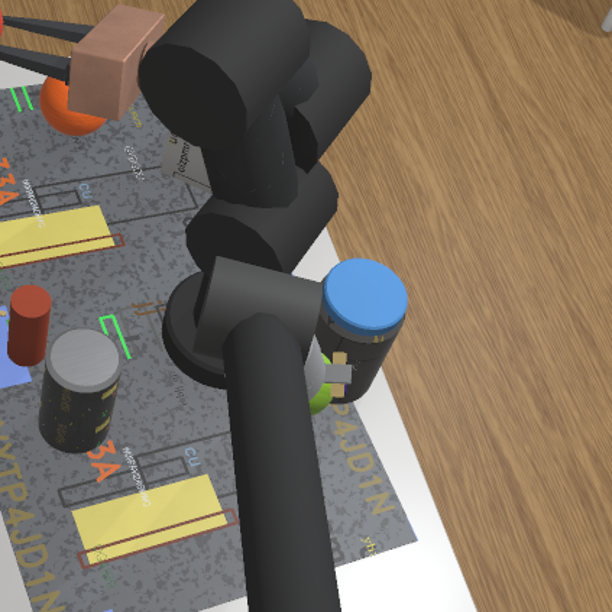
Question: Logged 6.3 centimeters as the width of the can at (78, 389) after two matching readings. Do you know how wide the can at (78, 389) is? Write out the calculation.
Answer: Real span ≈ 6.3 cm (as stated)
So the width is 6.3 cm.
